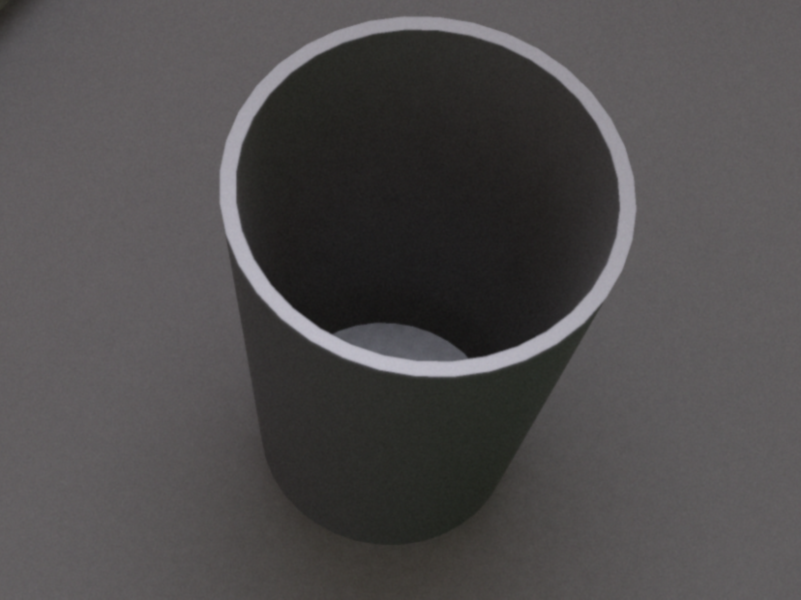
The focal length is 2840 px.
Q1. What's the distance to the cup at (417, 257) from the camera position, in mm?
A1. 615 millimetres.

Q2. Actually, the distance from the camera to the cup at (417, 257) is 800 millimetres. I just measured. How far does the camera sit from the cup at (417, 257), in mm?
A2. 800 millimetres.

